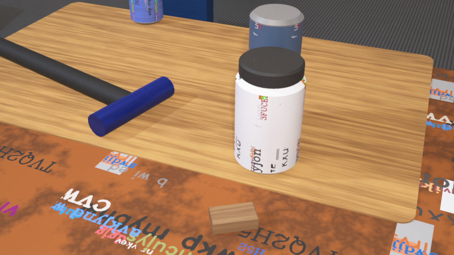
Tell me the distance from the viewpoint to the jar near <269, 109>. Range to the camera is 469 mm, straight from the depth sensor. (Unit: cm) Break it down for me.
Distance from the camera ≈ 46.9 cm, as given
There's nothing to calculate: the depth is 46.9 cm.
